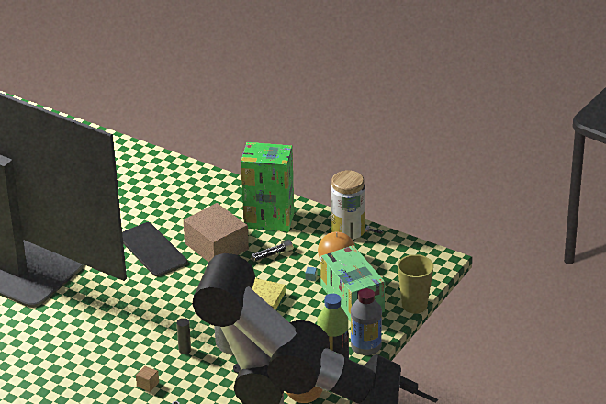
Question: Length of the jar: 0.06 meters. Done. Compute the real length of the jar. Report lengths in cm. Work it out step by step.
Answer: True size ≈ 6.0 cm, as given
No estimate is needed, so the answer is 6.0 cm.
